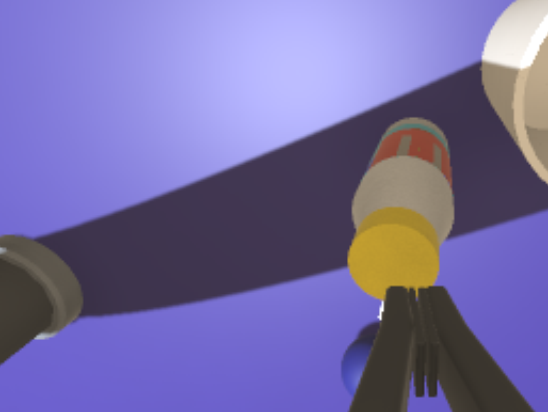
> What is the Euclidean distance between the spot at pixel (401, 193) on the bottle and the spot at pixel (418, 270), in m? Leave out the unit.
0.029
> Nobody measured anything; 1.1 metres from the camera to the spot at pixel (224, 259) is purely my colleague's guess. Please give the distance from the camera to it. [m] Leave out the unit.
0.318
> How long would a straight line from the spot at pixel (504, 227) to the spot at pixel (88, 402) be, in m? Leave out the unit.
0.423
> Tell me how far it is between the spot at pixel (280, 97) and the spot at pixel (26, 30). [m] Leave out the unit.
0.164
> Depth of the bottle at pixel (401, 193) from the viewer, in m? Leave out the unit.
0.139
